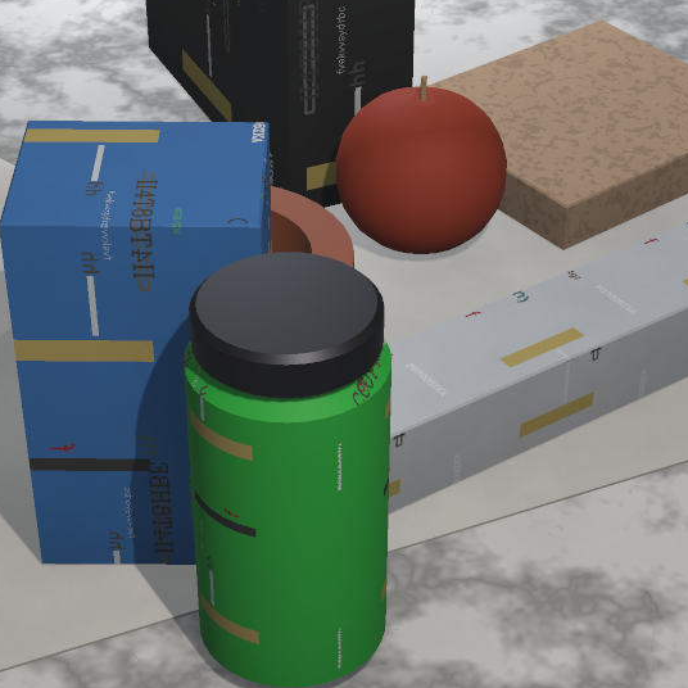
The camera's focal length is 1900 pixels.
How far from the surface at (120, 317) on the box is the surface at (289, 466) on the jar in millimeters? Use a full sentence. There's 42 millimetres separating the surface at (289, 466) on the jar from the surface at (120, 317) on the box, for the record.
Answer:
Measured in 3D, the distance from the surface at (289, 466) on the jar to the surface at (120, 317) on the box is 42 millimetres.
